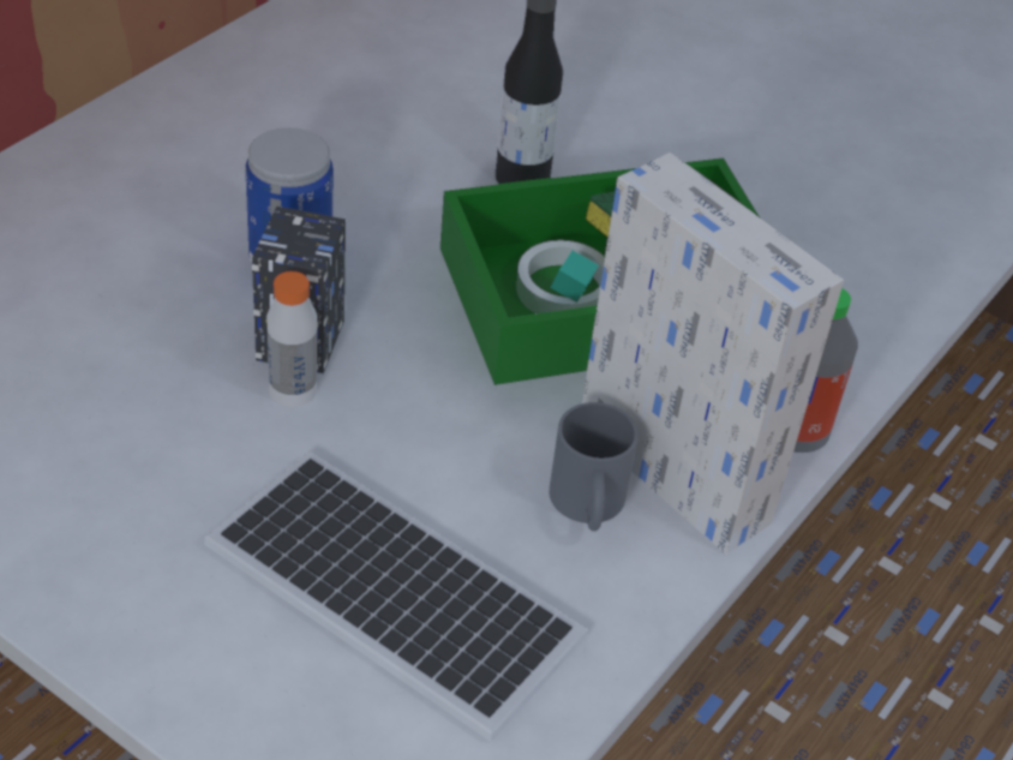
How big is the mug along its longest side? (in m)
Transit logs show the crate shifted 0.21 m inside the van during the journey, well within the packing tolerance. 0.1 m end to end.
